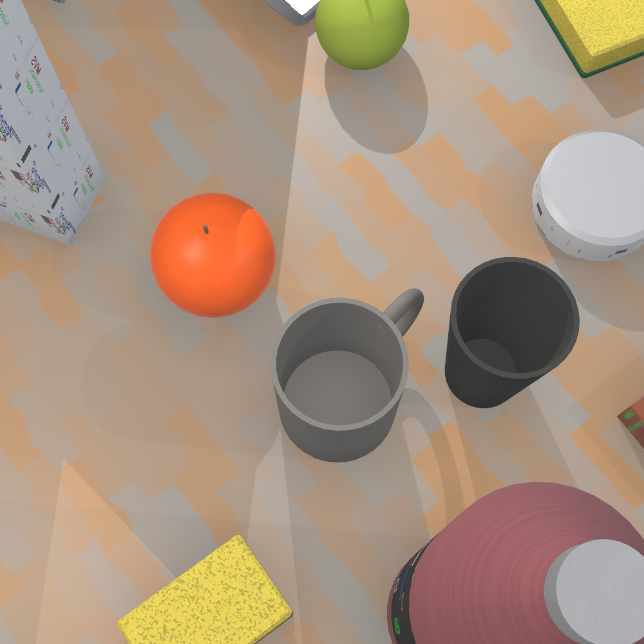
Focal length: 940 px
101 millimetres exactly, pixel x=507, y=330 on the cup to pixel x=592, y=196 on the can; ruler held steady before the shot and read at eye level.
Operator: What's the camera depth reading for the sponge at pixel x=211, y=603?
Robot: 509 millimetres.
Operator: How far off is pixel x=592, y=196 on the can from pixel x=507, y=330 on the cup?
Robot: 101 millimetres.
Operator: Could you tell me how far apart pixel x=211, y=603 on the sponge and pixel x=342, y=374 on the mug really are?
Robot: 154 millimetres.
